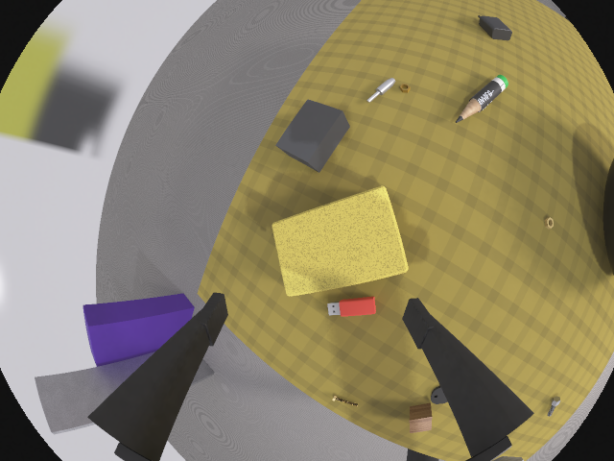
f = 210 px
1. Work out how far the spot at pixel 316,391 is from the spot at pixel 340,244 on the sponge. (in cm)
Roughly 17.4 centimeters.
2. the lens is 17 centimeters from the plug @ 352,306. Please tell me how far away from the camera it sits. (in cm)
17 centimeters, going by the figure you gave.
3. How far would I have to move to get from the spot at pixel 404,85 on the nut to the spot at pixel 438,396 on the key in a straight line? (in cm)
It comes to 31.6 centimeters.
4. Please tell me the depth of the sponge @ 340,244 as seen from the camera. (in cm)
15.4 centimeters from the camera.
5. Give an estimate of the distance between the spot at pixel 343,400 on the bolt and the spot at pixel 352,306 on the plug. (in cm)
It comes to 11.3 centimeters.
